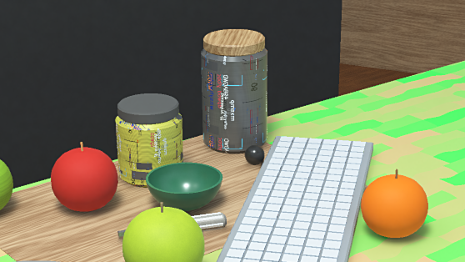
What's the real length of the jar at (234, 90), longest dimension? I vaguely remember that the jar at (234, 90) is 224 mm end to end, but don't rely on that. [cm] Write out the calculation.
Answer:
Depth ≈ 127.0 cm
Endpoints: (234, 29), (234, 153)
Span in pixels = 153 − 29 = 124 px
Focal length ≈ 970 px
Physical span = depth × span in pixels / focal length = 127.0 × 124 / 970 = 16.2 cm
